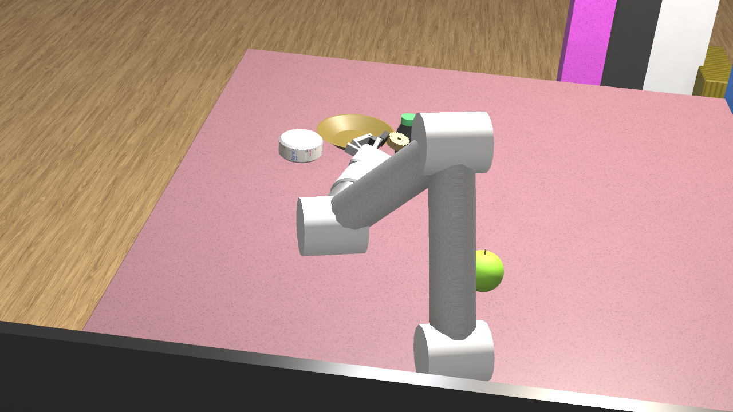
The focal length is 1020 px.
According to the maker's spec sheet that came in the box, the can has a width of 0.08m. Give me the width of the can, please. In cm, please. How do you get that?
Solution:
Actual size = 8.0 cm, as given
There's nothing to calculate: the width is 8.0 cm.
